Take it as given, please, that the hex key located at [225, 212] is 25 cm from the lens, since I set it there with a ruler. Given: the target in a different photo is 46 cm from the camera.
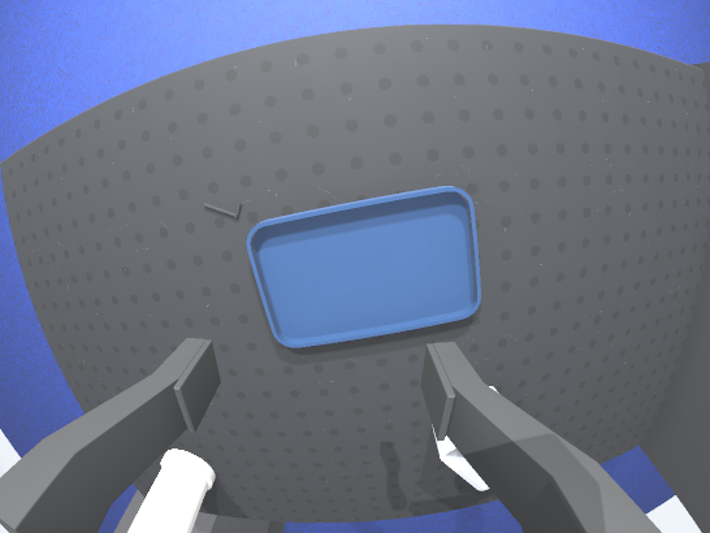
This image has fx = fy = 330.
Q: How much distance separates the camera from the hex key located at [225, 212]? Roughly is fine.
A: That's 25 cm.
